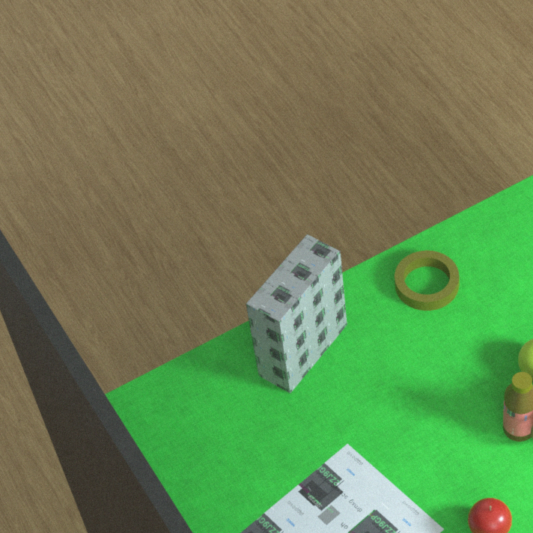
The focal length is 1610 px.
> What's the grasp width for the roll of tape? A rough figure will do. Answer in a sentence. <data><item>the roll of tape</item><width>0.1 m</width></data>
The true width of the roll of tape is 0.1 m.
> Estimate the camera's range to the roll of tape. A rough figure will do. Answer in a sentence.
The roll of tape is at a depth of 2.5 m.
